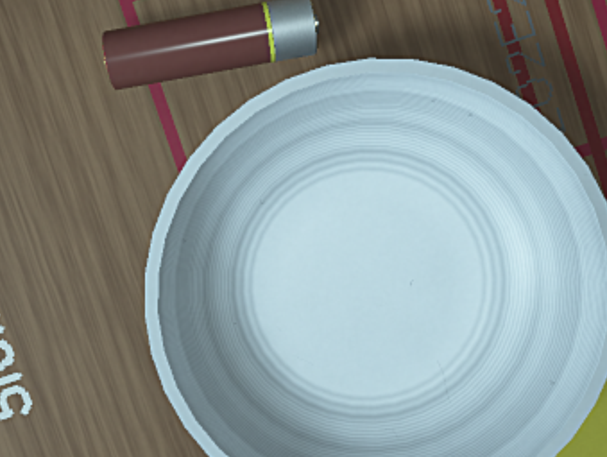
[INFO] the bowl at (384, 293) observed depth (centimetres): 18.4
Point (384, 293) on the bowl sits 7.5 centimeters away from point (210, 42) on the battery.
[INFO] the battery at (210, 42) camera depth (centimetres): 16.3
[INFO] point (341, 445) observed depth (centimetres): 18.1
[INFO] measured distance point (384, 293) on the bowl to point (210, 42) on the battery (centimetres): 7.5
